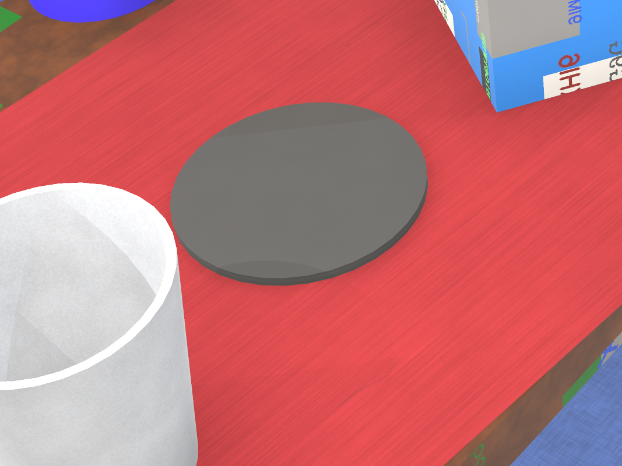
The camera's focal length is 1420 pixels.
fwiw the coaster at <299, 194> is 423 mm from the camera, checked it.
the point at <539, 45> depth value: 427 mm
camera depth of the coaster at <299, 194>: 423 mm
